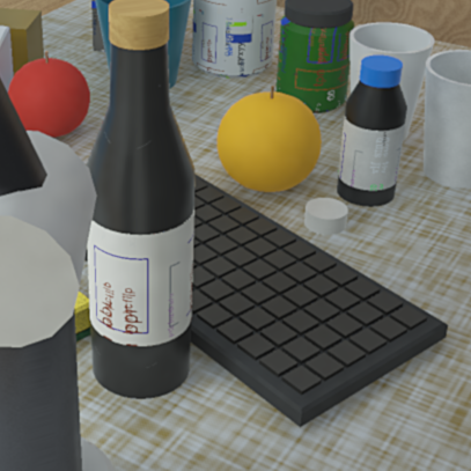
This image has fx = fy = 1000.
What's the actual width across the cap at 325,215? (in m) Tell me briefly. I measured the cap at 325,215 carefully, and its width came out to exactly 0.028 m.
0.028 m wide.

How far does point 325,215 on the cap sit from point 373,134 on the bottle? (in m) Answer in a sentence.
I get 0.065 m.

